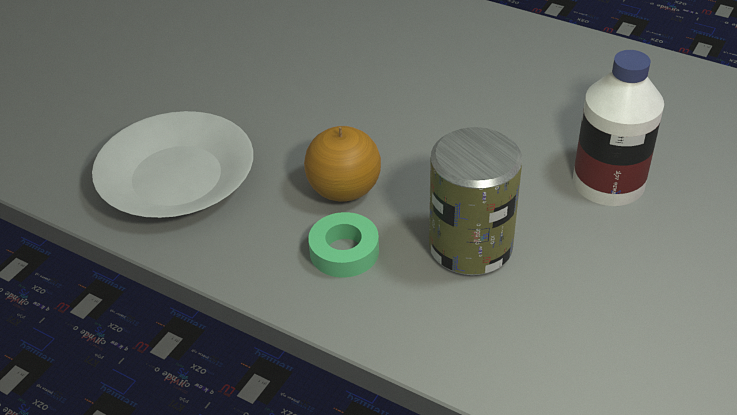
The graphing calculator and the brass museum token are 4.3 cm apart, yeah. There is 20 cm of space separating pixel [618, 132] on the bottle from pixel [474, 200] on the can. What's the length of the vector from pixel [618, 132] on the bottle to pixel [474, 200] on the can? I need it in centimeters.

20 cm

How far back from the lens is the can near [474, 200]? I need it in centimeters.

96.3 cm

